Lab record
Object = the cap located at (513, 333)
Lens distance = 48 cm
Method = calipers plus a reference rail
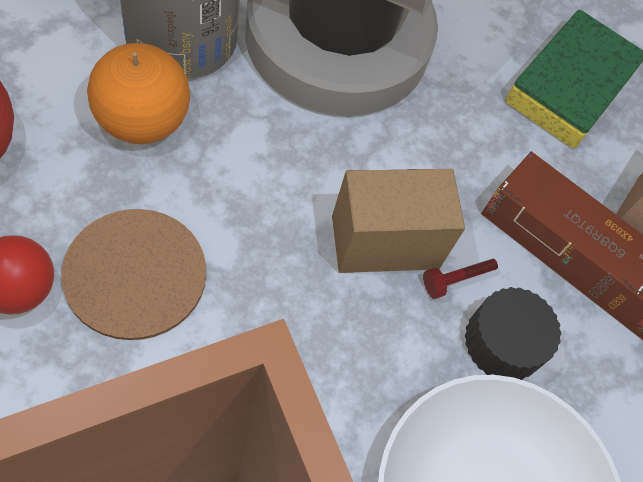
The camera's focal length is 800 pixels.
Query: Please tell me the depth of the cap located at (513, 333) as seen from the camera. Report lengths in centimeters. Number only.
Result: 48
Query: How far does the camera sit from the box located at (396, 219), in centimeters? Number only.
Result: 46.8
